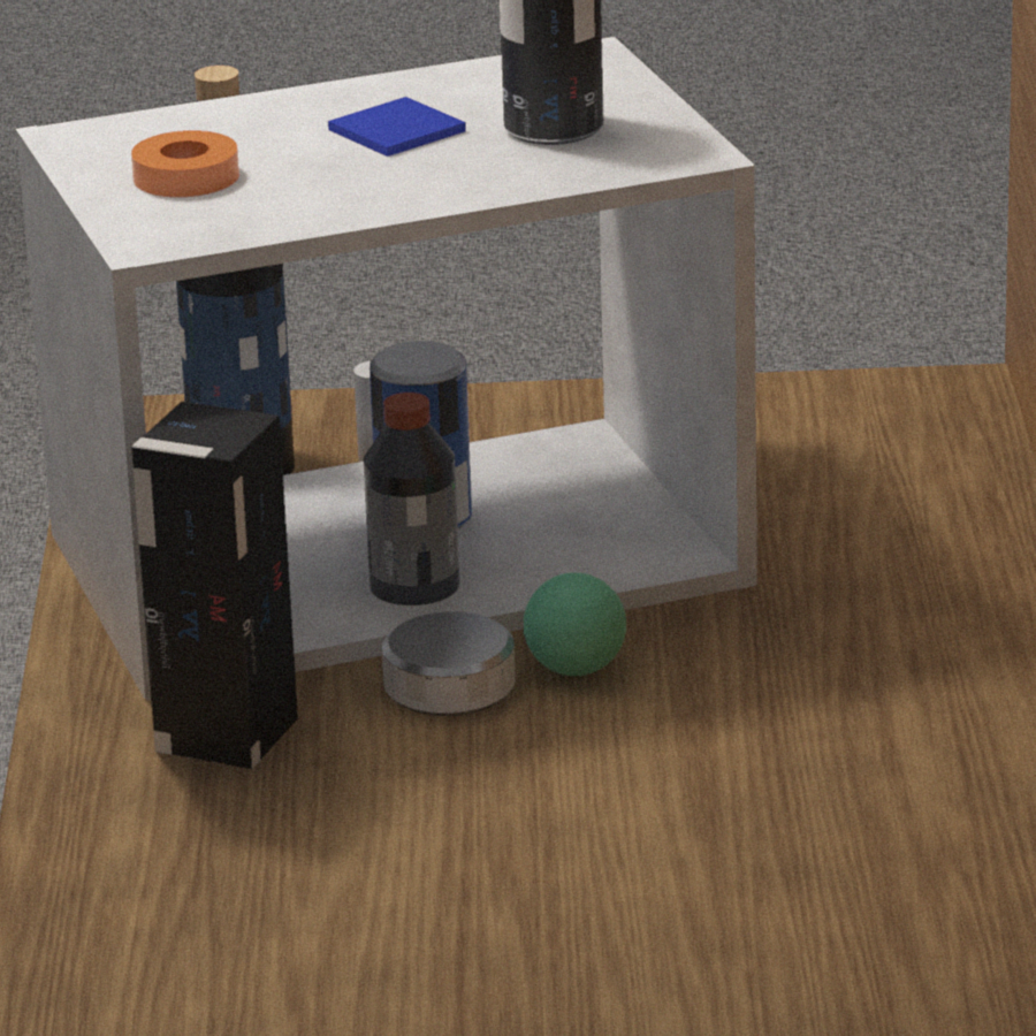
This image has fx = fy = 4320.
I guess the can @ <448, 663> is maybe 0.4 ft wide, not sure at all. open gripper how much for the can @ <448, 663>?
Maybe 0.3 ft.
